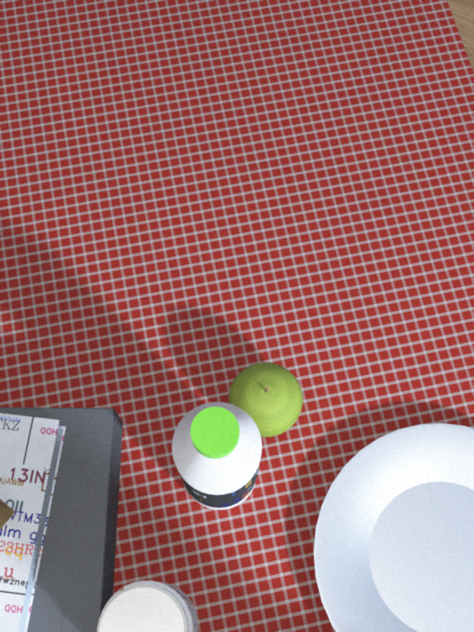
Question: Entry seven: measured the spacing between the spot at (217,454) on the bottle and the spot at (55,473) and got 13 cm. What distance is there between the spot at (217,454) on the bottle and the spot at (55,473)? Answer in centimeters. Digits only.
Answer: 13

